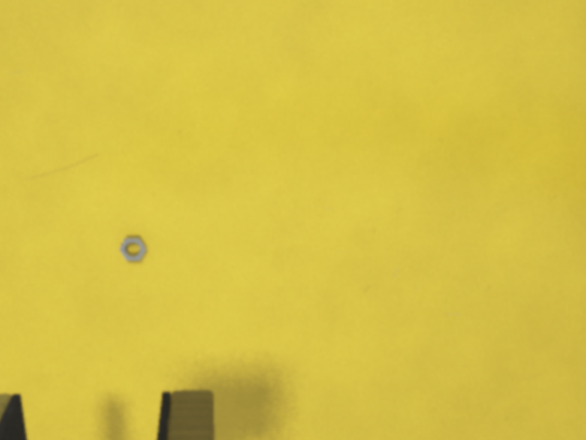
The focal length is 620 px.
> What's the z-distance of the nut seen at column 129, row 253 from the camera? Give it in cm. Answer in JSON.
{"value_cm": 34}
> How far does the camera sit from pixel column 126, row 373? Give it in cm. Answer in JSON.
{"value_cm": 36.5}
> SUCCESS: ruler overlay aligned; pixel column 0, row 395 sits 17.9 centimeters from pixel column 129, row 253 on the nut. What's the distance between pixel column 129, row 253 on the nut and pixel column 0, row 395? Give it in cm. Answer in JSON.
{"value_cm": 17.9}
